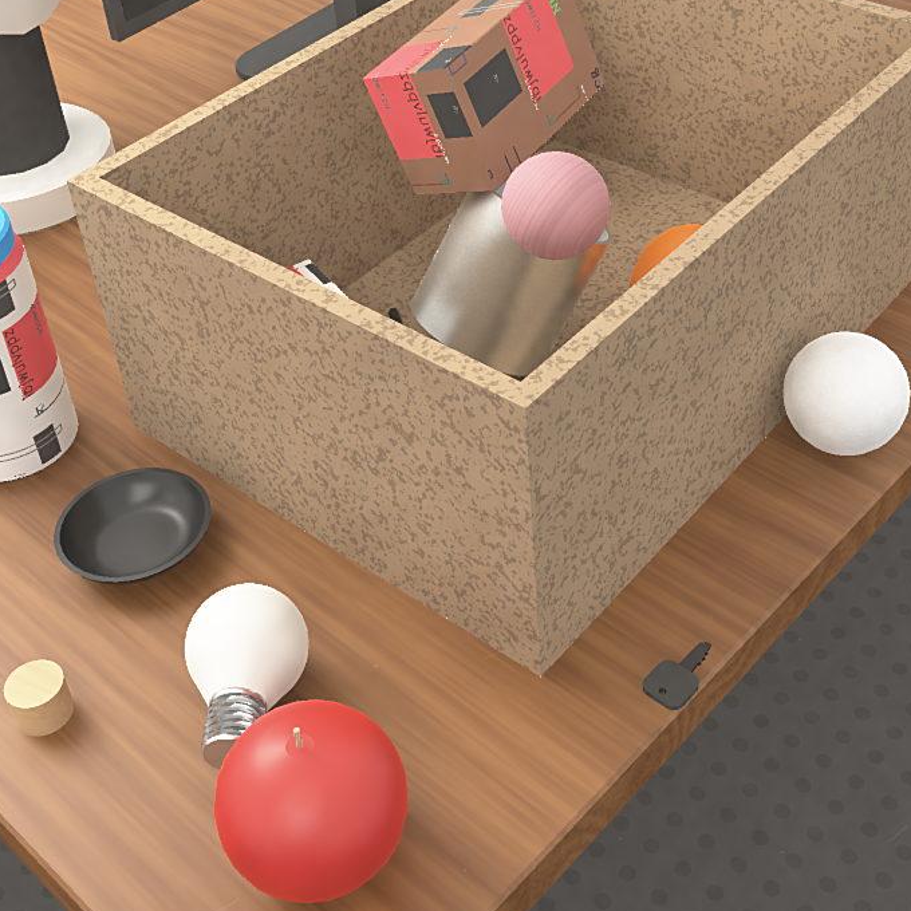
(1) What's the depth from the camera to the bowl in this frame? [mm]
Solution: about 770 mm
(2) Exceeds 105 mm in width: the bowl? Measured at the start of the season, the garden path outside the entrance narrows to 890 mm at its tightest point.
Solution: no
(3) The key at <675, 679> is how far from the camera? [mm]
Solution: about 672 mm
